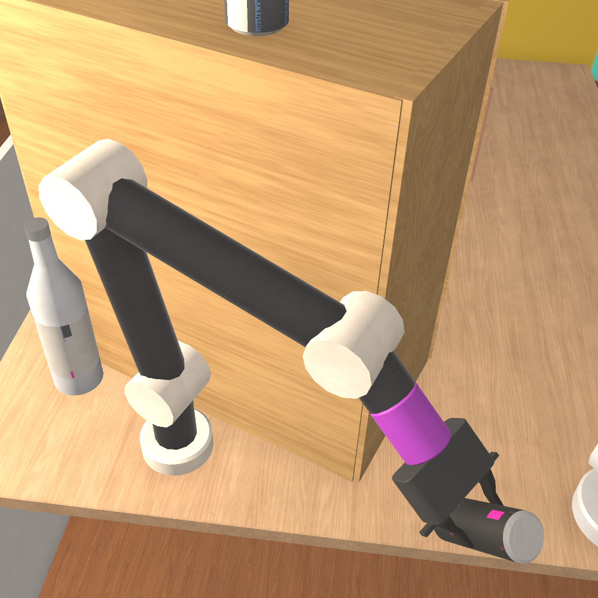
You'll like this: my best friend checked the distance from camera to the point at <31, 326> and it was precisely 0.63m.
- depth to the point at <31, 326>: 0.63m
